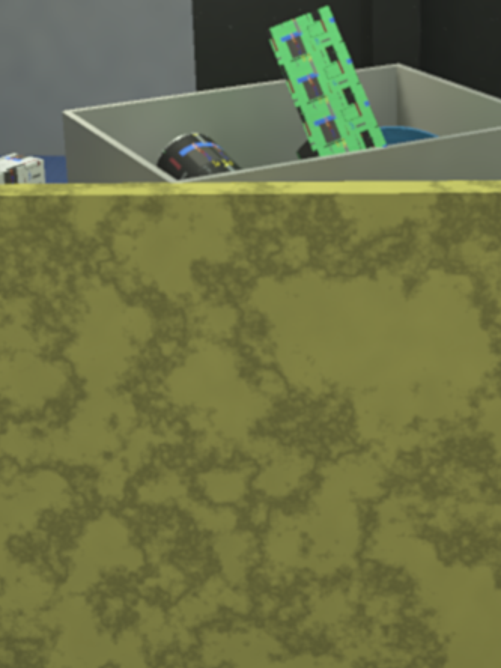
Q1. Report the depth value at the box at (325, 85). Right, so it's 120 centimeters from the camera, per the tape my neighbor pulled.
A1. 120 centimeters.

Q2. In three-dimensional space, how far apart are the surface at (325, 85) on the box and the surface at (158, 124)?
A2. Approx. 21.5 centimeters.

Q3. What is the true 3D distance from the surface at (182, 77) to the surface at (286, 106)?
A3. Approx. 256.5 centimeters.

